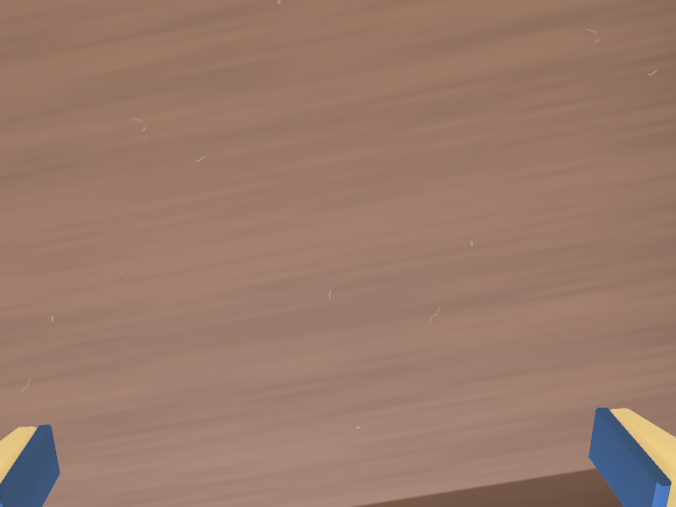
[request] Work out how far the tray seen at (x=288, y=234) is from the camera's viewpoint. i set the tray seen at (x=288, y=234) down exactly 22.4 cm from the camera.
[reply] 22.4 cm
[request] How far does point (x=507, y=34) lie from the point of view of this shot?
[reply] about 21.2 cm
